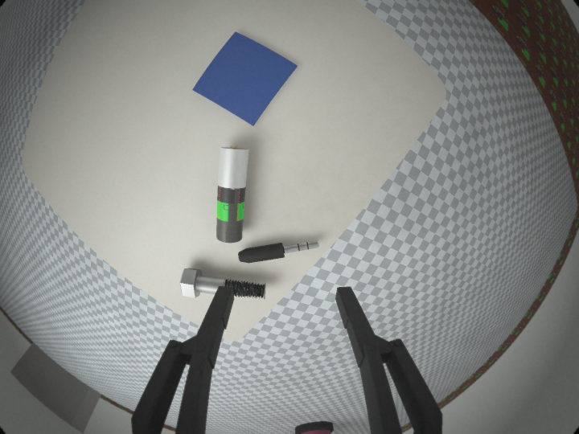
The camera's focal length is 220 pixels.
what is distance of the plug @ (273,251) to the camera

17.7 centimetres.

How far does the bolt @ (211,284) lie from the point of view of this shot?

17.8 centimetres.

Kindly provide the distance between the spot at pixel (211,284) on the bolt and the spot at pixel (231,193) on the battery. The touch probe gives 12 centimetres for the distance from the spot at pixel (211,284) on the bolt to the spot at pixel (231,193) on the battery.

12 centimetres.

